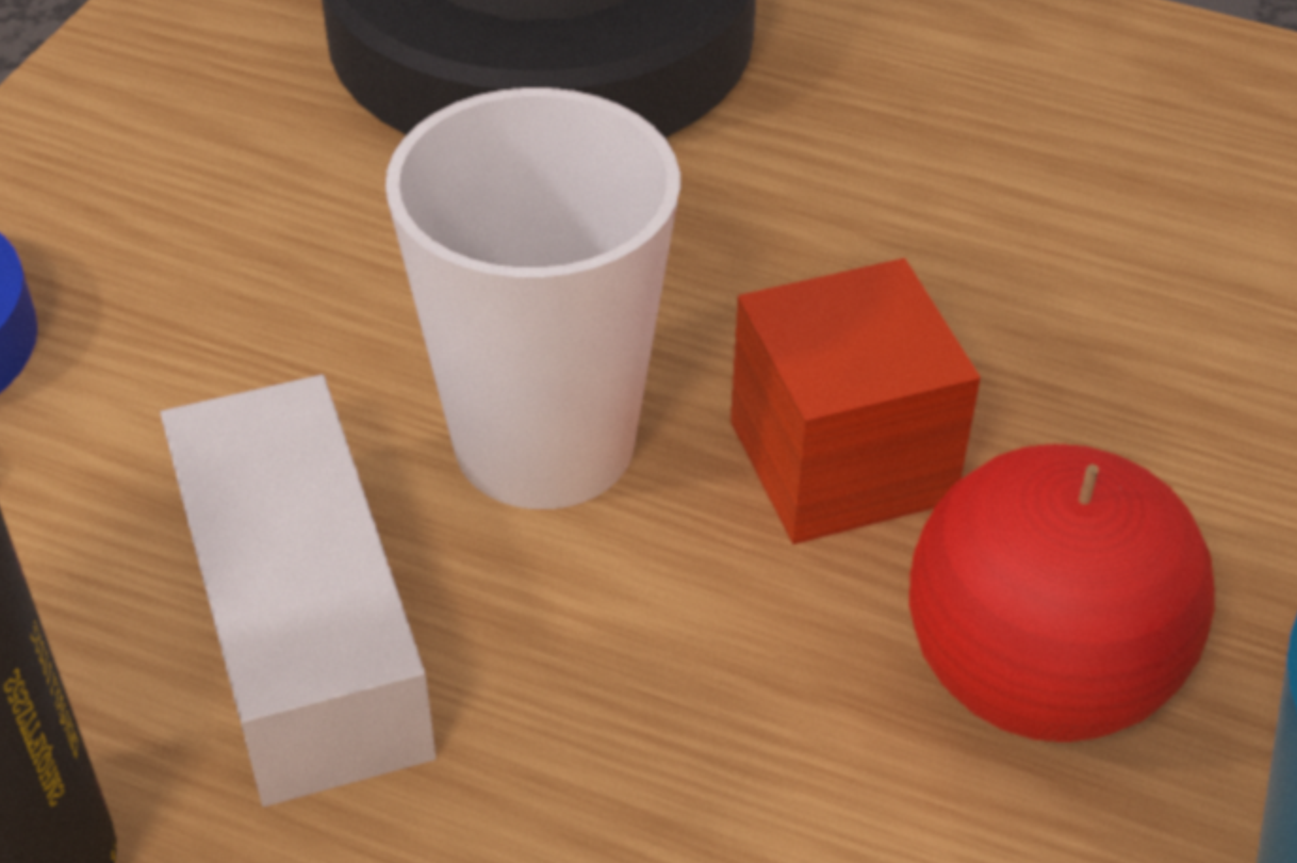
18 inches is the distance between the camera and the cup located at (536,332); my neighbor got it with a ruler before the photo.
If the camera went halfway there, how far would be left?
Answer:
9 inches
